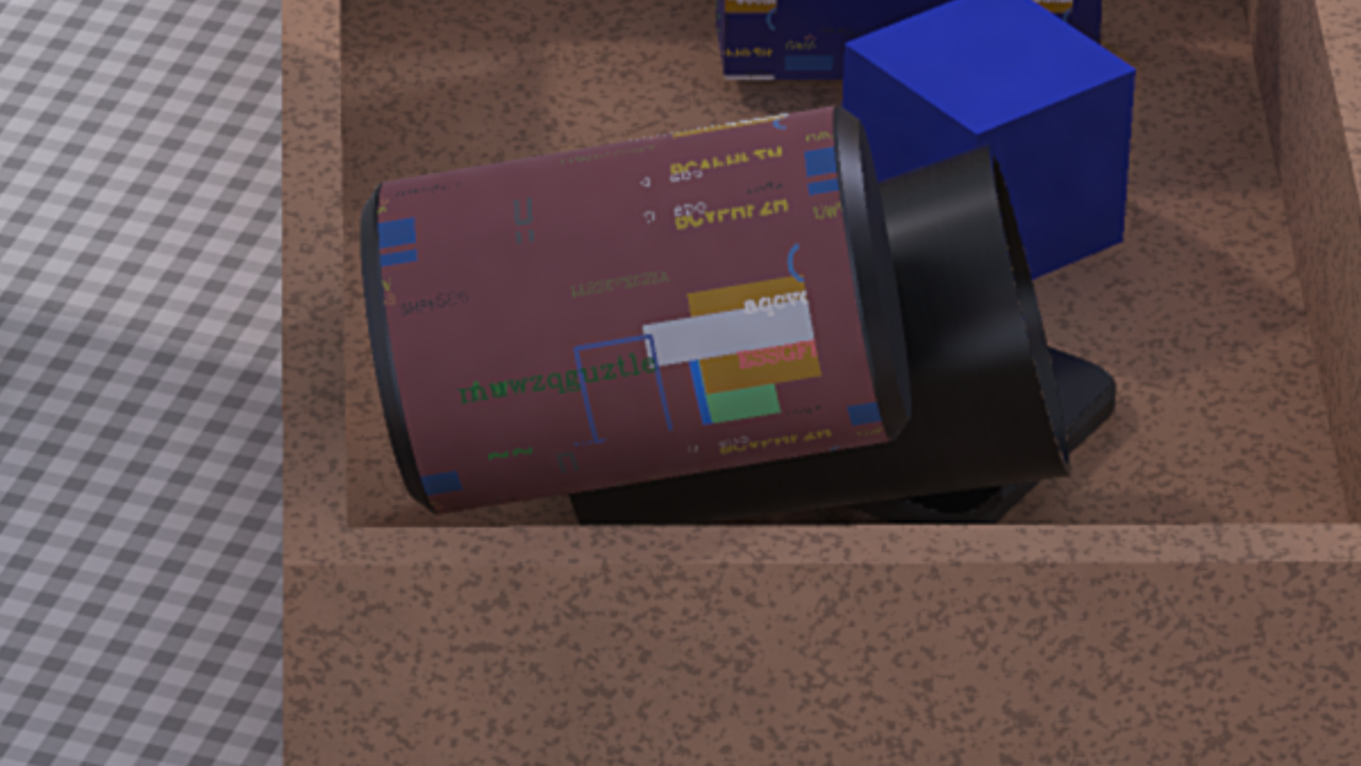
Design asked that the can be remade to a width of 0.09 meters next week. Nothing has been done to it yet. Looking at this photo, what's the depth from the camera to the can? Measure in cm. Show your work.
Physical size ≈ 7.3 cm
Edge pixels: (605, 146), (660, 478)
Size in pixels = √((660 - 605)² + (478 - 146)²) = 337 px
Focal length ≈ 7440 px
Distance from the camera = focal length × physical size / size in pixels = 7440 × 7.3 / 337 = 161.2 cm
